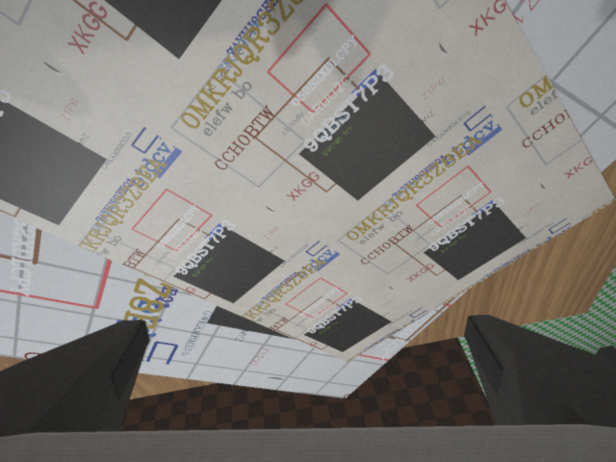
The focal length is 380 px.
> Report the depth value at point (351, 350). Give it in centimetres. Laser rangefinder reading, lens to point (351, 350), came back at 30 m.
About 29.9 cm, going by the photo. Is 30 m a typo?
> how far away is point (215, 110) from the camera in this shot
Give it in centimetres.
Its depth is about 15.8 cm.
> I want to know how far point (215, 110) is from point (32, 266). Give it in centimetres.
Roughly 13.4 cm.
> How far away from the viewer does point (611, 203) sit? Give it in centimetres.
Estimated at 22.5 cm.
